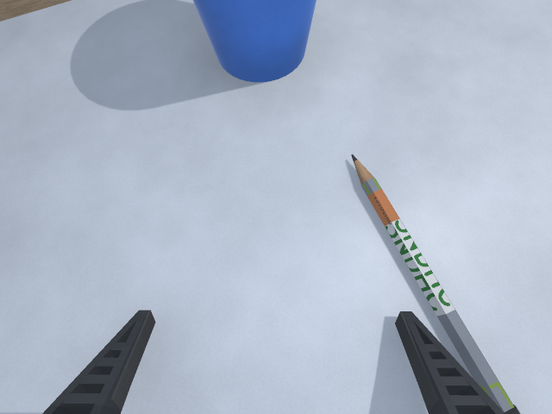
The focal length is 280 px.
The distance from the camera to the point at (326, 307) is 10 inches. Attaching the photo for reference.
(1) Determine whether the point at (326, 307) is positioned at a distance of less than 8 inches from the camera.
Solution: No.
